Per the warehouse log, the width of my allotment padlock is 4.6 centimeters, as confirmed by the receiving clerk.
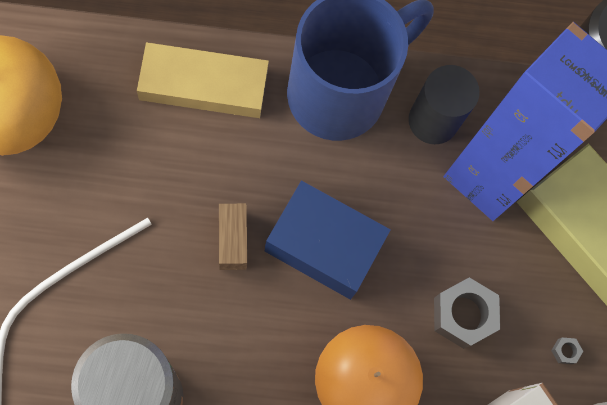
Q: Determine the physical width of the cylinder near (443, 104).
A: Roughly 3.4 centimeters.
